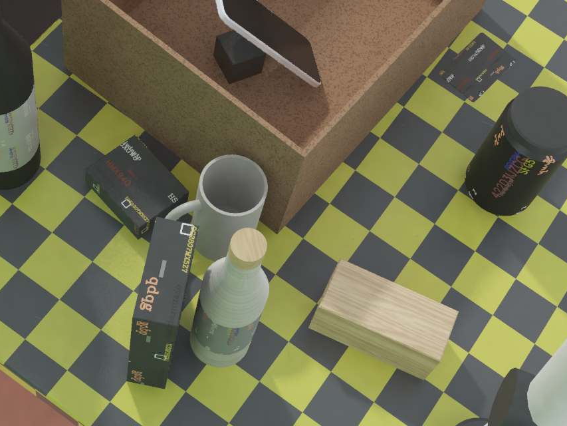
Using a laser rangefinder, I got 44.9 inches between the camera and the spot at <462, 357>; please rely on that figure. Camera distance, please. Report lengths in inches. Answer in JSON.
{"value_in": 44.9}

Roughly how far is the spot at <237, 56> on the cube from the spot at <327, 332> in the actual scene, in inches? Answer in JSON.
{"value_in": 12.4}

